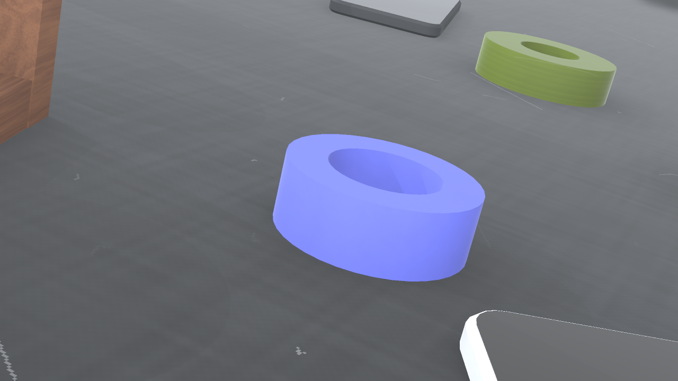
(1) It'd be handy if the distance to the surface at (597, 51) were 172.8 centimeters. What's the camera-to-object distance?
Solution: approximately 66.3 centimeters
